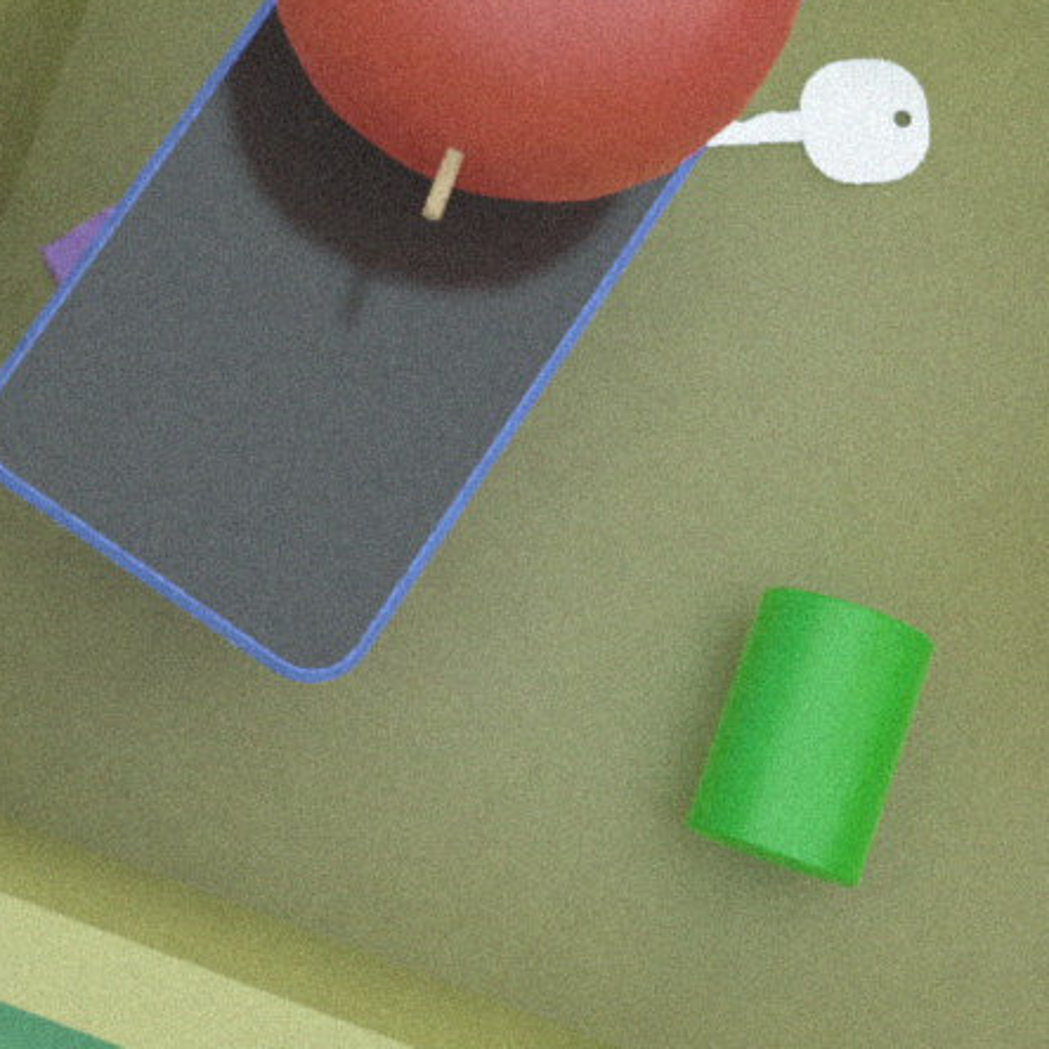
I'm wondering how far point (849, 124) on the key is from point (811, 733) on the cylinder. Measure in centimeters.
12.8 cm
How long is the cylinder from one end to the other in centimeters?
4.9 cm
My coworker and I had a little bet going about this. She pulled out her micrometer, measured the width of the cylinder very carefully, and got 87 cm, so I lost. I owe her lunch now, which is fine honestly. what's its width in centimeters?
I think there's been a mix-up: it looks like 3.2 cm, not 87 cm.
